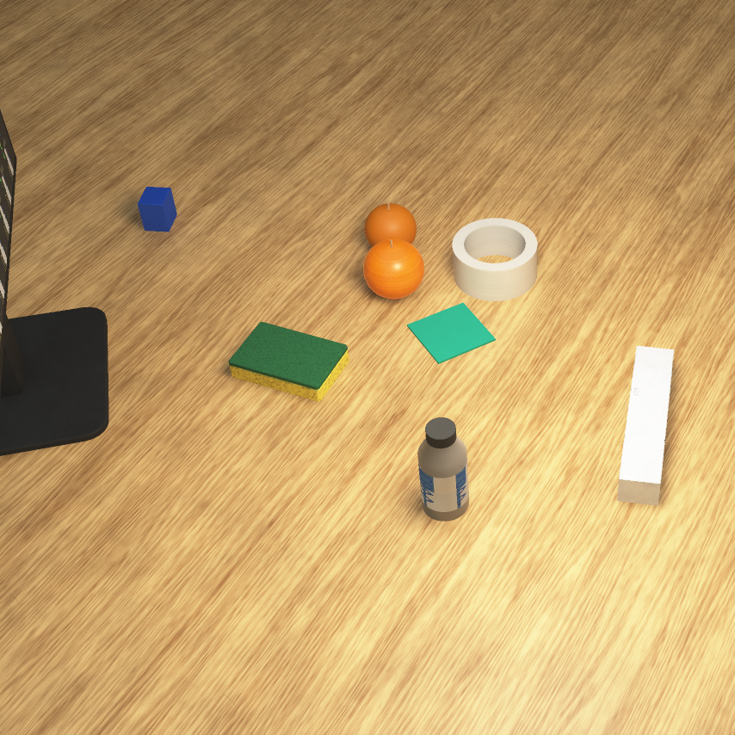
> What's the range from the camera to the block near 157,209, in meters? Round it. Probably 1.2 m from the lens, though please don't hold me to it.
1.6 m
